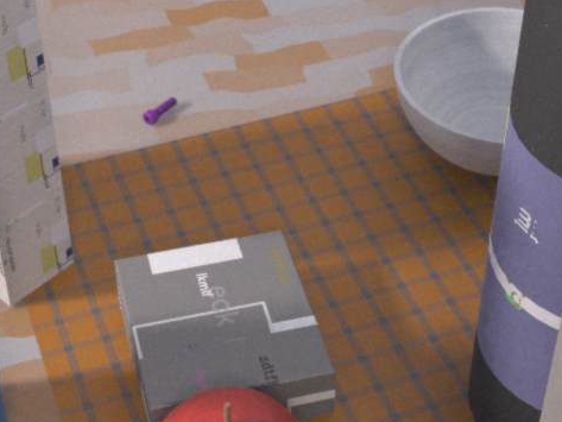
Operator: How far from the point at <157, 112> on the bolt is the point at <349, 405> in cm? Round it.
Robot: 21 cm
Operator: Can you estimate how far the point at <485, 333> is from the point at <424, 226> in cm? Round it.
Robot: 13 cm
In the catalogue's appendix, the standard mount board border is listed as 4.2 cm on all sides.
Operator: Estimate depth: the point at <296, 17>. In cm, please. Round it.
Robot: 77 cm
